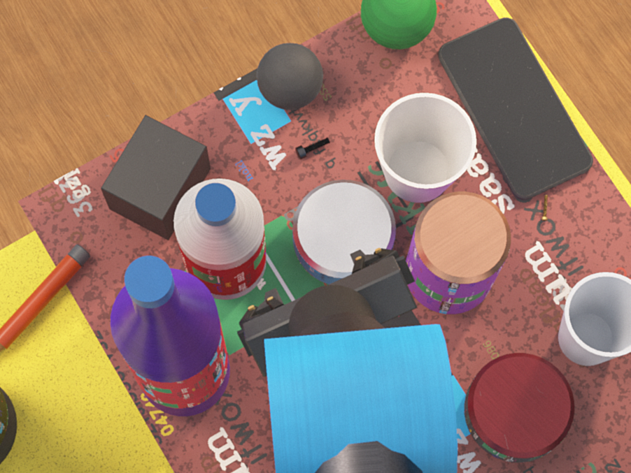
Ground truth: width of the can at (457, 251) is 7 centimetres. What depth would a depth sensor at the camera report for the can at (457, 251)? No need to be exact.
110 centimetres
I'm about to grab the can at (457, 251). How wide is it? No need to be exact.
7 centimetres
